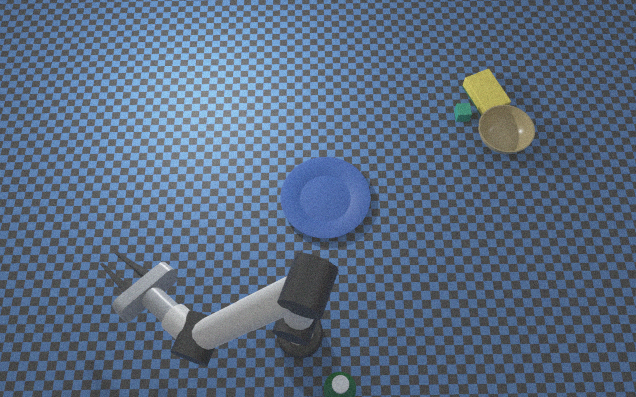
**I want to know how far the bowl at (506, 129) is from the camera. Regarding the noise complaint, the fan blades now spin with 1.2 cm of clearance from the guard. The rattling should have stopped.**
153.3 cm

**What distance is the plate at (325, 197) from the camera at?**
146.1 cm

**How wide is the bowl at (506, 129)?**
12.6 cm

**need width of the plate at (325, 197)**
20.5 cm

